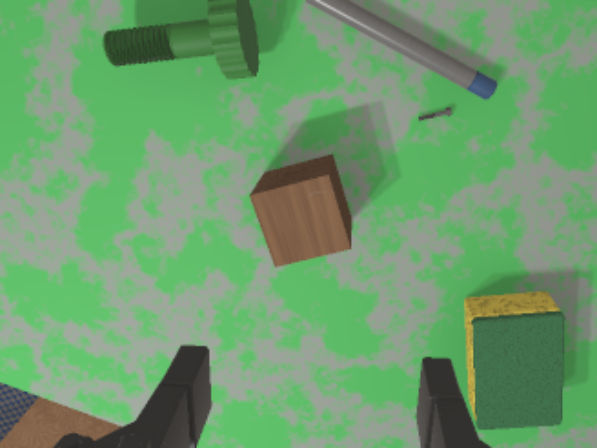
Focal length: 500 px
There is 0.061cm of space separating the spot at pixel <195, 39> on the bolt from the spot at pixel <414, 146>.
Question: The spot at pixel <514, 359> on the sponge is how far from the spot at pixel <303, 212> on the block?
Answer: ~17.3cm

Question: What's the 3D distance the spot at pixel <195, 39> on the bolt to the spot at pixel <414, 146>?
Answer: I think there's been a mix-up: it looks like 14.4cm, not 0.061cm.

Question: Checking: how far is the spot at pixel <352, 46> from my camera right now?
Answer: ~29.3cm

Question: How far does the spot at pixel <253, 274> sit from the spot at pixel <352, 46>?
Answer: ~16.8cm

